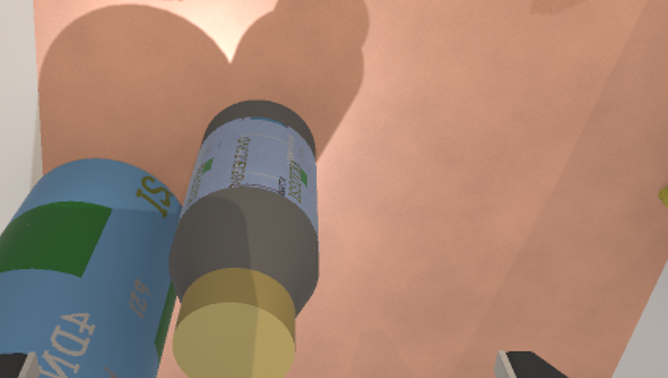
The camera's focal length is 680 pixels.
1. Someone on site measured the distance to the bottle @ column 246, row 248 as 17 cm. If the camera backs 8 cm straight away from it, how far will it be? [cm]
25 cm.
